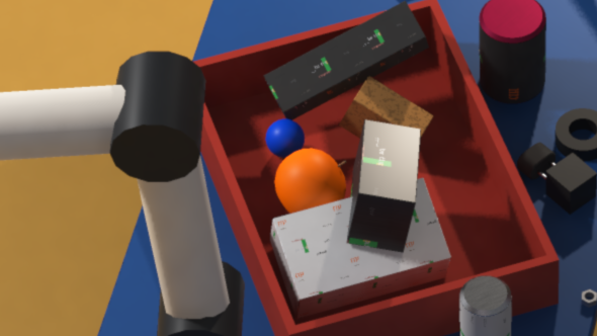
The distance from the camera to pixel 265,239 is 4.29 m.
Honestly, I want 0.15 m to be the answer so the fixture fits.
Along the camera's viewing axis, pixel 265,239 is 4.29 m out.
